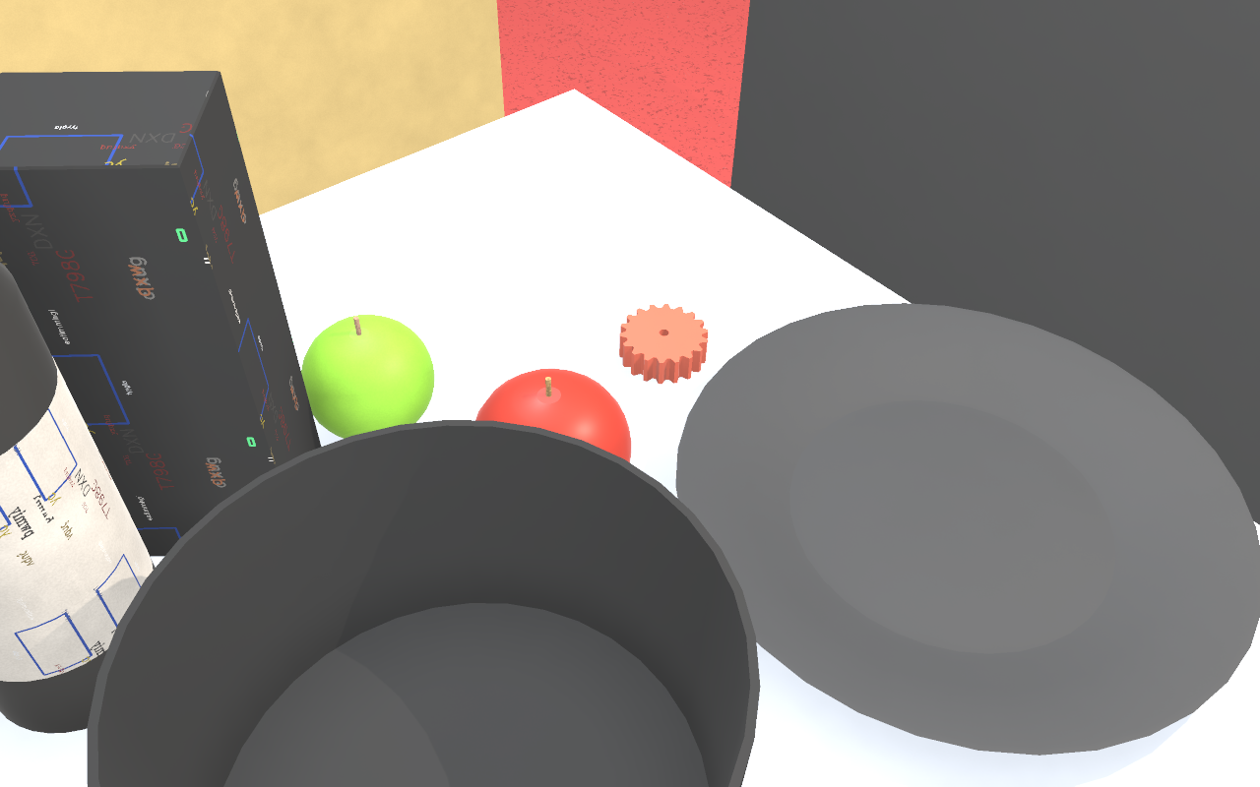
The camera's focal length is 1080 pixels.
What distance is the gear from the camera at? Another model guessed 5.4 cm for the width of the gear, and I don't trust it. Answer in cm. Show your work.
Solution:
Actual span ≈ 4.7 cm
Edges: (619, 343), (707, 343)
Apparent span = 707 - 619 = 88 px
Depth = focal length × actual span / apparent span = 1080 × 4.7 / 88 = 57.7 cm
